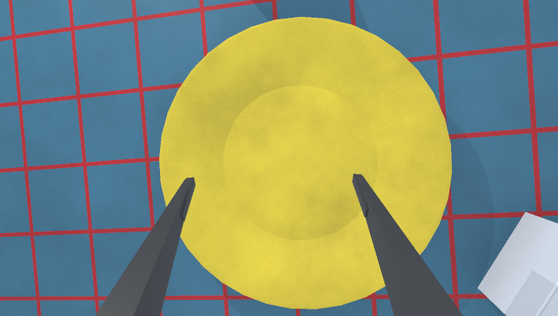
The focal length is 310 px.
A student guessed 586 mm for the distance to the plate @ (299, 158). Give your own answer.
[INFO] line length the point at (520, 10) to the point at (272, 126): 191 mm
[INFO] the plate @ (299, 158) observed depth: 239 mm
